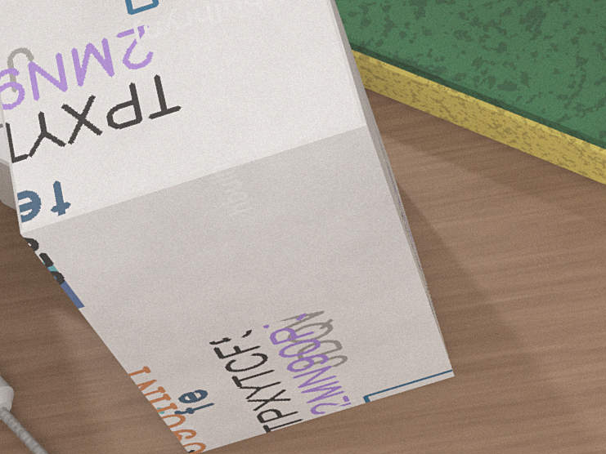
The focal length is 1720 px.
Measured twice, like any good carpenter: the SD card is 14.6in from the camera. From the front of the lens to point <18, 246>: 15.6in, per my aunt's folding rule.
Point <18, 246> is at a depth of 15.6in.
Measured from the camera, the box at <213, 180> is 10.8in away.
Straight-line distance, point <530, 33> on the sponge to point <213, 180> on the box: 4.7in.
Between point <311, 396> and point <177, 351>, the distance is 1.6in.
